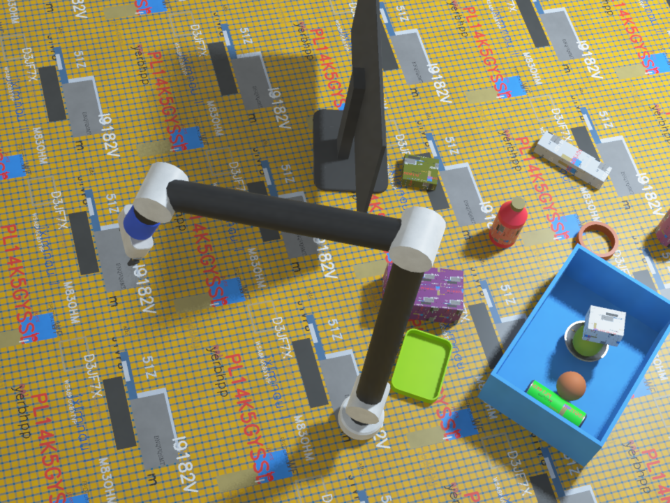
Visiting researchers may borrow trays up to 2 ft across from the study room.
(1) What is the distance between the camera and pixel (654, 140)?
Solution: Depth: 9.9 ft.
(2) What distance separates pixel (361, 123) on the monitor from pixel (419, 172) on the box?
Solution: Roughly 0.8 ft.
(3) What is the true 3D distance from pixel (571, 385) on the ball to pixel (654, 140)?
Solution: Roughly 2.5 ft.
